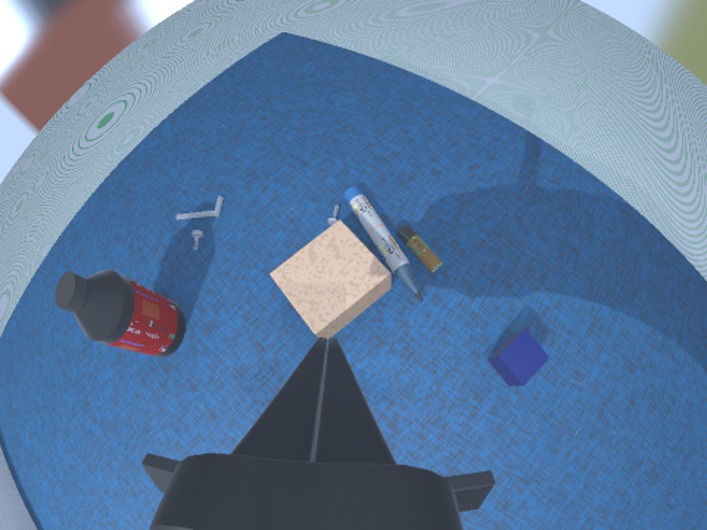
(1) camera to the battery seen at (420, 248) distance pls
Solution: About 11.4 in.
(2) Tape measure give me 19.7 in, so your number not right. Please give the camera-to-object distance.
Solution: 19.7 in.
